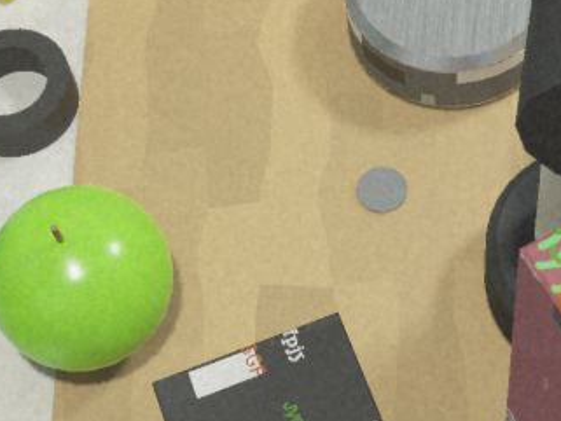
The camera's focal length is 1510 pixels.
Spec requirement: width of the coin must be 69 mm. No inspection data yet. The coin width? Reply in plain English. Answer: That'd be about 19 mm.
